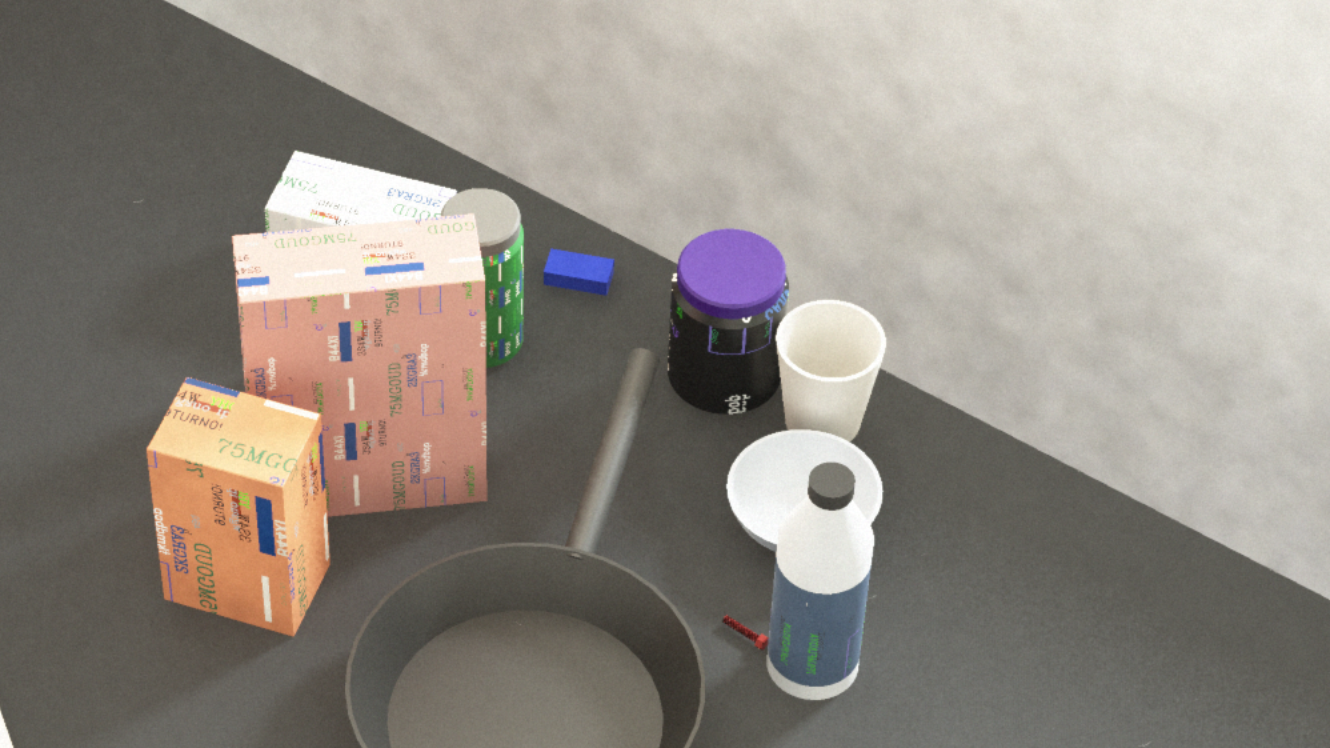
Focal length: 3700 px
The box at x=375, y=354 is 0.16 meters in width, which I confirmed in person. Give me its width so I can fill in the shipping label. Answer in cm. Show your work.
True size = 16.0 cm (as stated)
There's nothing to calculate: the width is 16.0 cm.
